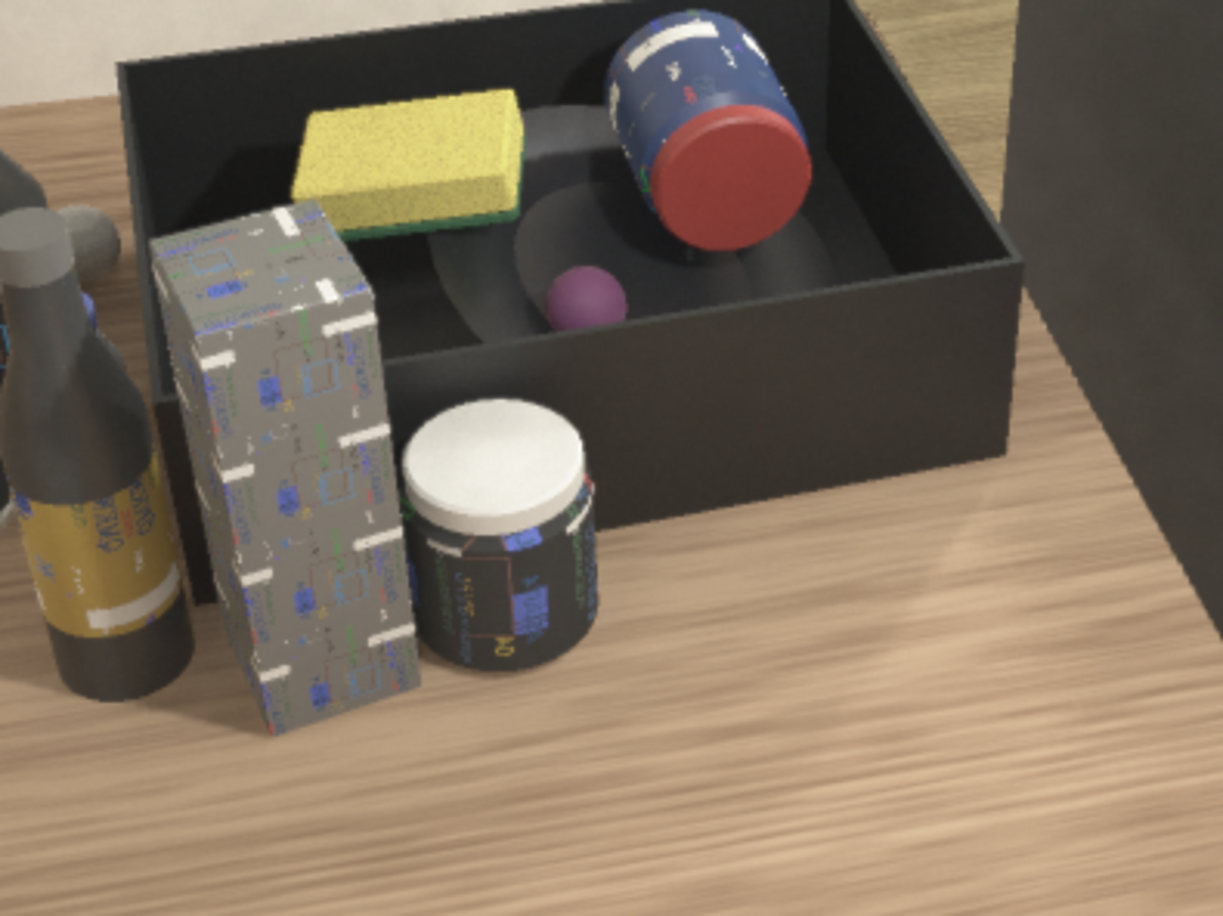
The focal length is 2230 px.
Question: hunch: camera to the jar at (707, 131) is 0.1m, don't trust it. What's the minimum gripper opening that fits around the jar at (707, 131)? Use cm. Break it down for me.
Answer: Depth ≈ 112.9 cm
Opposite edges: (633, 168), (783, 93)
Span in pixels = √((783 − 633)² + (168 − 93)²) = 168 px
Physical span = depth × span in pixels / focal length = 112.9 × 168 / 2230 = 8.5 cm
